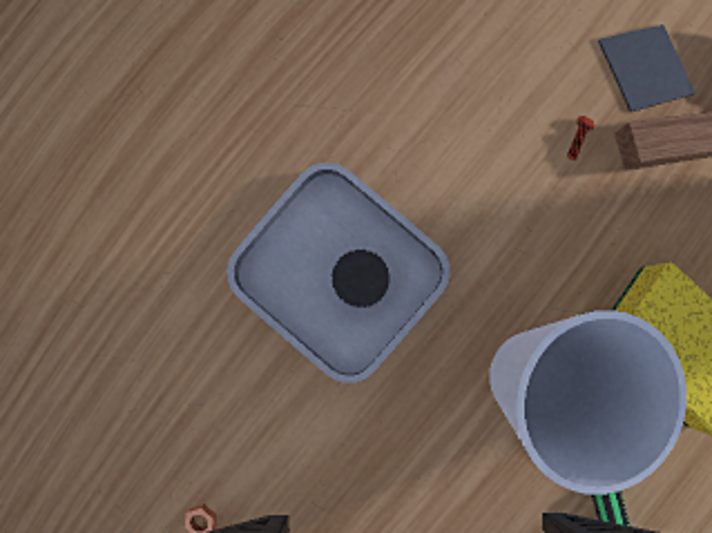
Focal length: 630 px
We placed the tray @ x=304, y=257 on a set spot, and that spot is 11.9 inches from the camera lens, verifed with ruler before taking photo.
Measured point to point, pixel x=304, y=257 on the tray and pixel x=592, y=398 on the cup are 5.9 inches apart.
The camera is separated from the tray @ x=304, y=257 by 11.9 inches.
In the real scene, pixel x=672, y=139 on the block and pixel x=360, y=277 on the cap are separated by 6.7 inches, point to point.
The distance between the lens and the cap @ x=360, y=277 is 10.9 inches.
